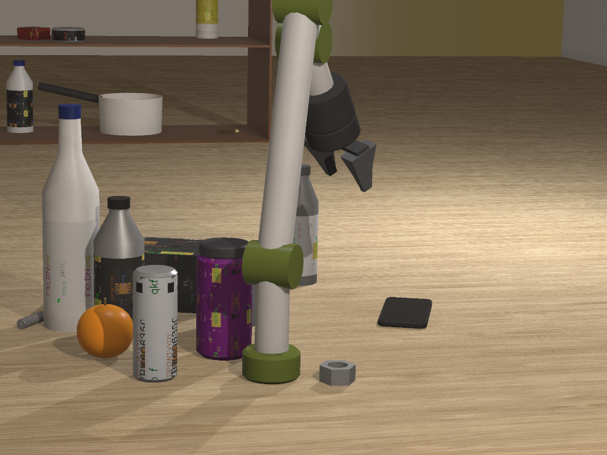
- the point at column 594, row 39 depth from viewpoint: 6.43 meters
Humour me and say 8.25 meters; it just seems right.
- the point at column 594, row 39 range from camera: 6.43 meters
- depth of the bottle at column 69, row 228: 1.89 meters
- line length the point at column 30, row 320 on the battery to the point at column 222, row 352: 0.3 meters
